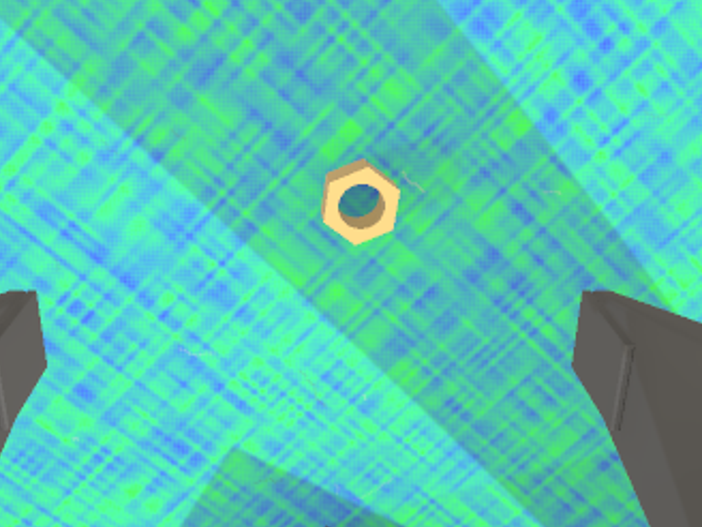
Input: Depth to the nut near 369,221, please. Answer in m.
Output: 0.199 meters
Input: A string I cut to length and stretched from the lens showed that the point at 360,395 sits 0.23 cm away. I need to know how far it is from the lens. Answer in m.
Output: It looks closer to 0.226 meters, so I'd double-check that 0.23 cm.
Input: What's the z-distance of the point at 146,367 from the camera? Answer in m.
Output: 0.214 meters
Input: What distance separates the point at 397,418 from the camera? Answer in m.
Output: 0.231 meters
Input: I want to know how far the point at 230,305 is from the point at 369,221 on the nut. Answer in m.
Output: 0.048 meters
